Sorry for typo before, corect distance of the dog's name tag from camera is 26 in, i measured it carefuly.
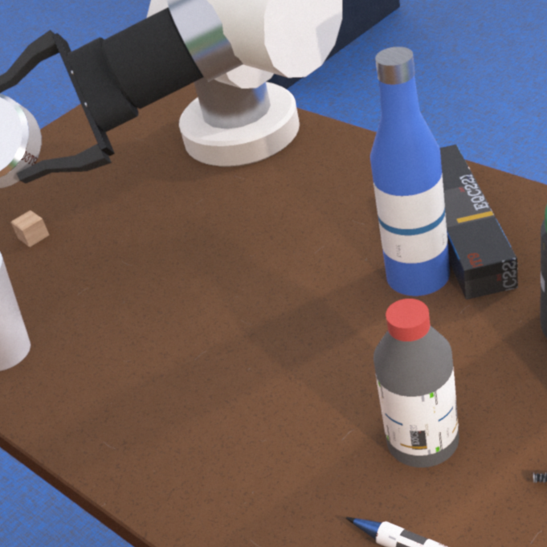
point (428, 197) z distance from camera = 32 in.
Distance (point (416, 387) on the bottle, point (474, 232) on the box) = 9.8 in.
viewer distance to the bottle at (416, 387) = 26.5 in.
